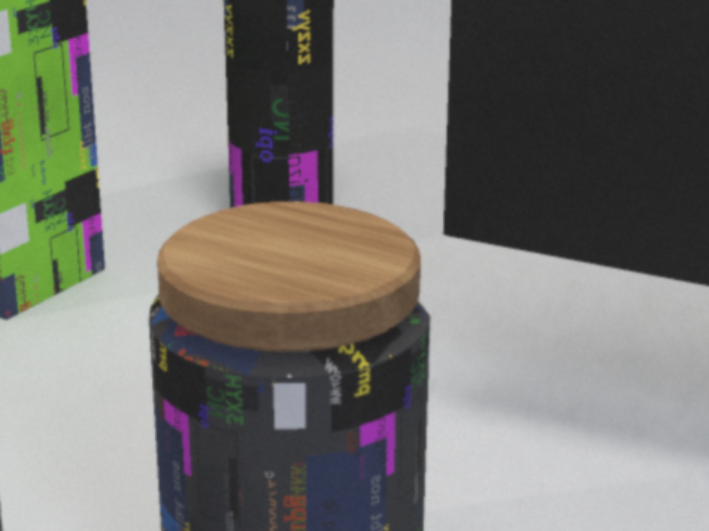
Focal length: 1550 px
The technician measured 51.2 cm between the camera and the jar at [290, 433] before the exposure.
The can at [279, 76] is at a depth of 88.1 cm.
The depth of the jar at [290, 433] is 51.2 cm.
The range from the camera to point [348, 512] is 53 cm.
